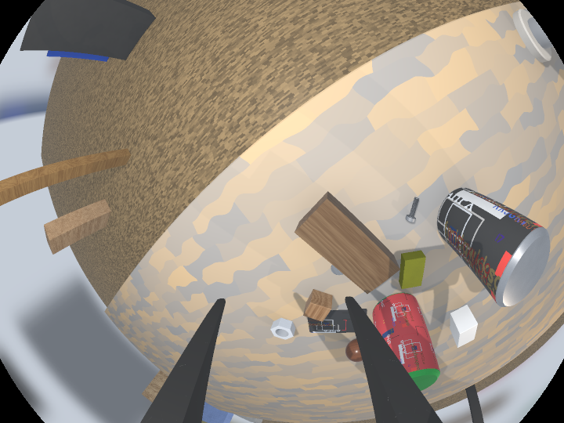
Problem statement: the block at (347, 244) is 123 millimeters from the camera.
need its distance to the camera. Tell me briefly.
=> The block at (347, 244) has a depth from the camera of 123 millimeters.
